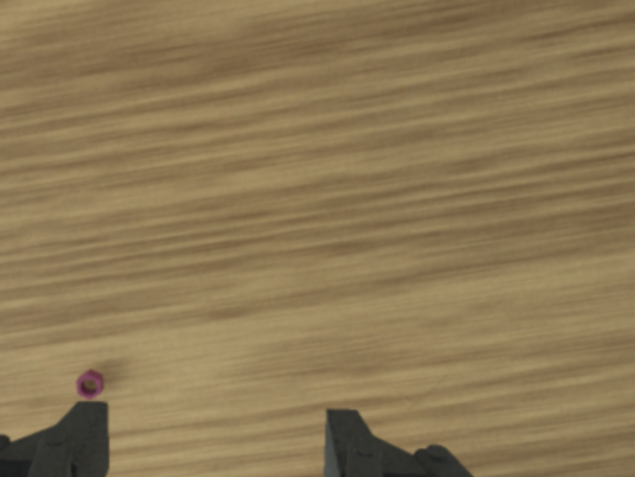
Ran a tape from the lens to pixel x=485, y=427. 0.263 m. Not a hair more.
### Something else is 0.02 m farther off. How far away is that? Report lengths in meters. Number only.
0.283

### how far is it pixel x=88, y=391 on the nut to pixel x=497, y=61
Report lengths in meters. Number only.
0.203

